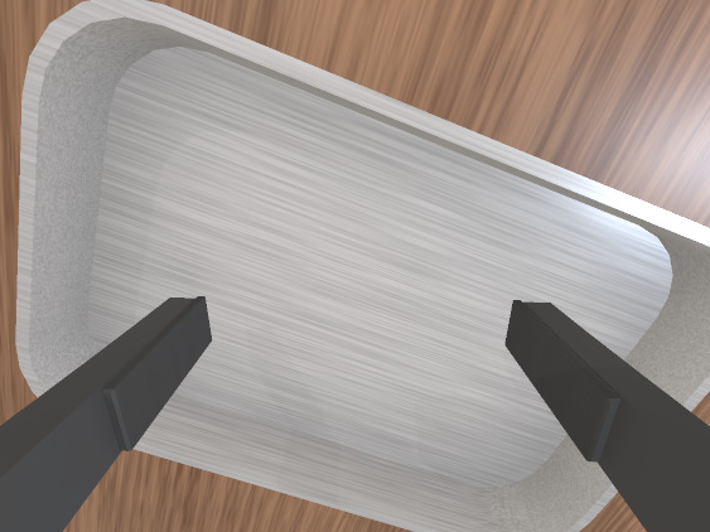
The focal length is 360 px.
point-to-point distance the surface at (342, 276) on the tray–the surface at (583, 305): 81 millimeters
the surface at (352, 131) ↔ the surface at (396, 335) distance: 68 millimeters
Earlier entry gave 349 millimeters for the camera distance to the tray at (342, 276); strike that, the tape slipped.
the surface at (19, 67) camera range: 103 millimeters
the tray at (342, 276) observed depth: 118 millimeters
